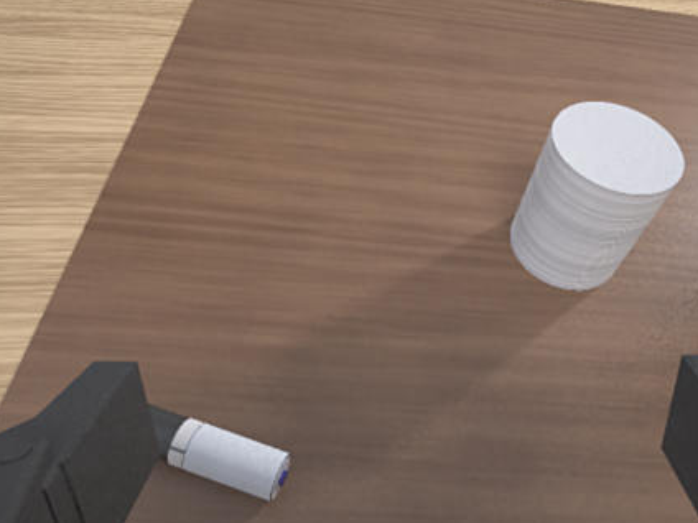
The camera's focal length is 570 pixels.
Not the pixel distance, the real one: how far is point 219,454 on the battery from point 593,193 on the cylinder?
Around 14.9 cm.
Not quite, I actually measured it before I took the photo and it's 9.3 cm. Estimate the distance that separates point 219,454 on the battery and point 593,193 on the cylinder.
9.3 cm.
